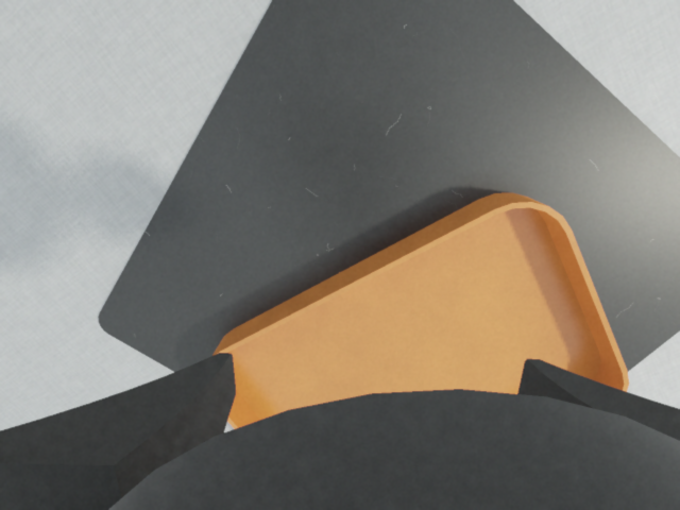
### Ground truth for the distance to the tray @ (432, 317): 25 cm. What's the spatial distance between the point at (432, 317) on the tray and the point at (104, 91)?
25 cm

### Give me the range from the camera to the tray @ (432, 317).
25 cm

